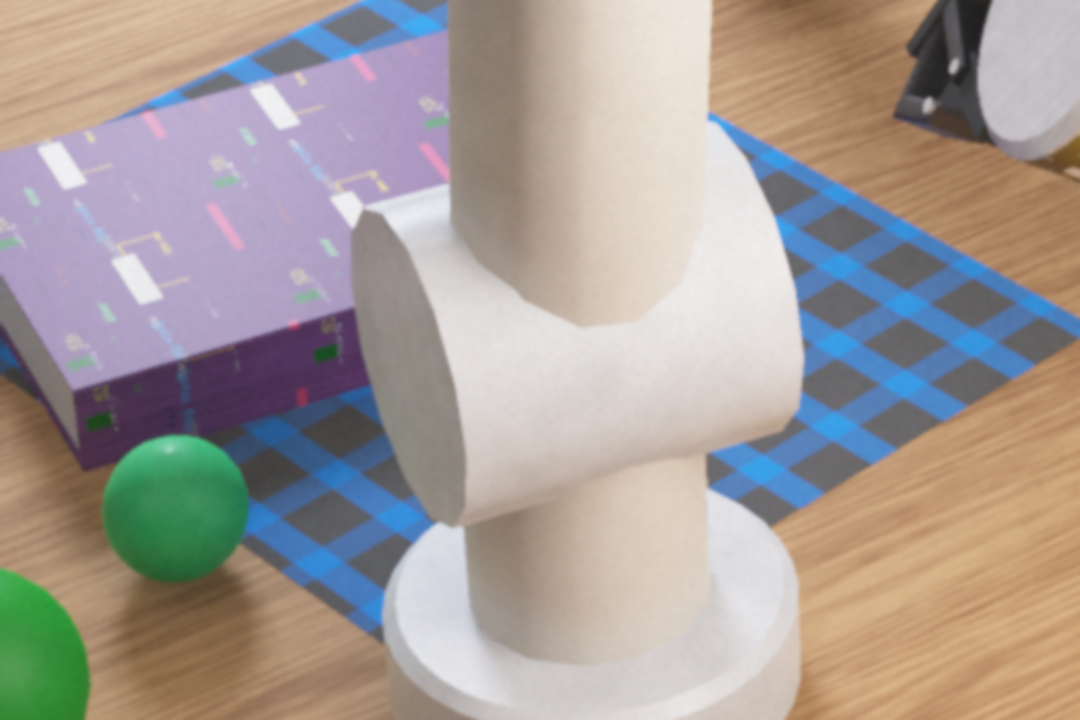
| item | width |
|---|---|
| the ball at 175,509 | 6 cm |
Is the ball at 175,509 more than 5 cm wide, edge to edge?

yep

